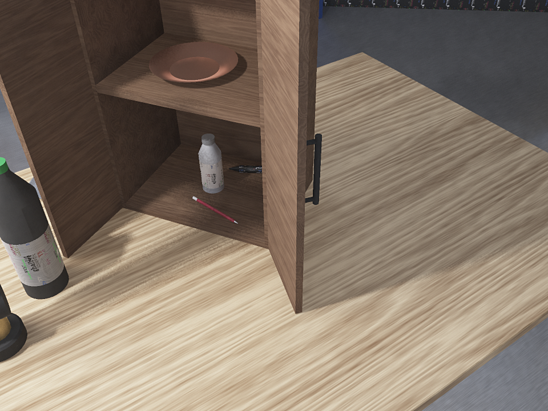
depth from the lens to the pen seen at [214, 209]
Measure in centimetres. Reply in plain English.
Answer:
It's roughly 129.8 cm from the lens.
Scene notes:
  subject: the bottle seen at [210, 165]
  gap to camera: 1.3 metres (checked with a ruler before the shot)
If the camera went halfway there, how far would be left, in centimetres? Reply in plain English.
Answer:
That would be 65 cm.
